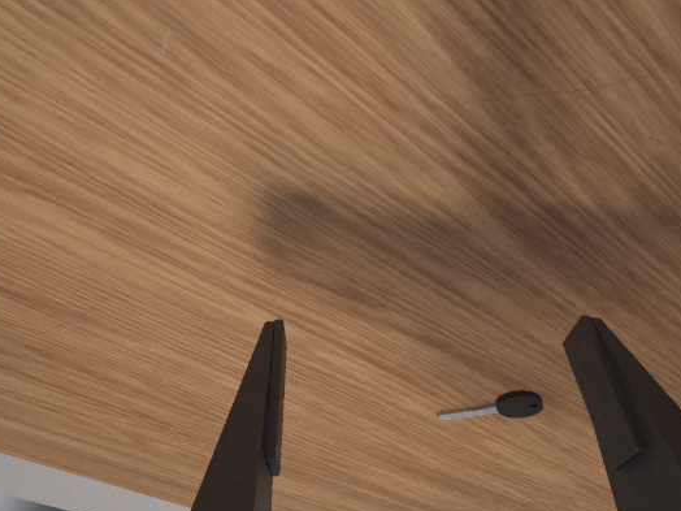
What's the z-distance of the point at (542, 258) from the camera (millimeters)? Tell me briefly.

Around 167 mm.

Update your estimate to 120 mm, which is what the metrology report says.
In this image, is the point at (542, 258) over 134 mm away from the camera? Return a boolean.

False

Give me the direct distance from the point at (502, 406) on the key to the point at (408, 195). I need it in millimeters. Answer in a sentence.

I get 98 mm.

